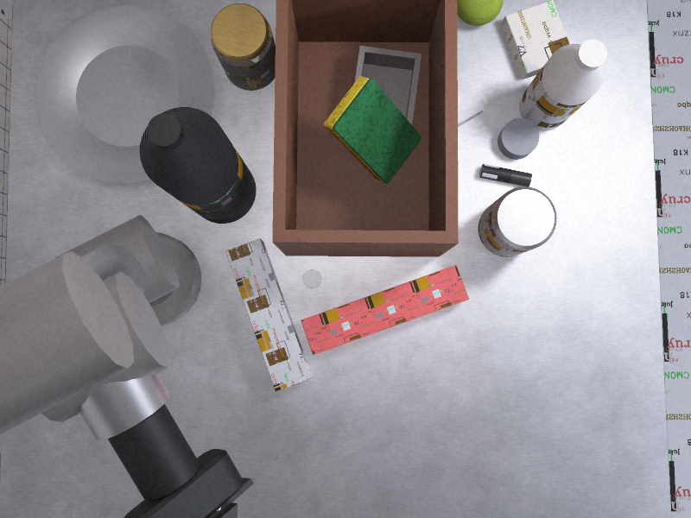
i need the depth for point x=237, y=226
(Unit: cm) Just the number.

96.8

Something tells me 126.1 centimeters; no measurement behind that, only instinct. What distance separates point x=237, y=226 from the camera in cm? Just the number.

96.8

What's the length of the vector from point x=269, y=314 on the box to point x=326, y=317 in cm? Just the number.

7.2

